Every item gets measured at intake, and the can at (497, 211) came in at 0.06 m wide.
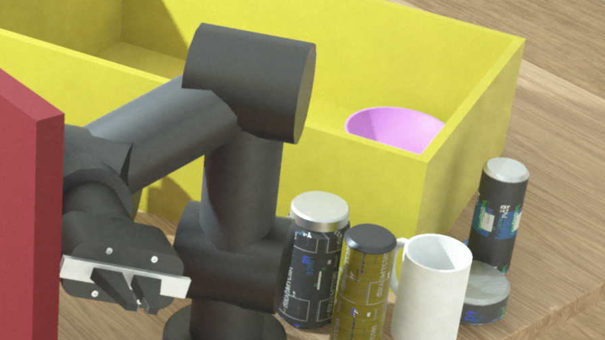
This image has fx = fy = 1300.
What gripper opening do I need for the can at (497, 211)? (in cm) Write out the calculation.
Actual span: about 6.0 cm (from the question)
No estimate is needed, so the answer is 6.0 cm.
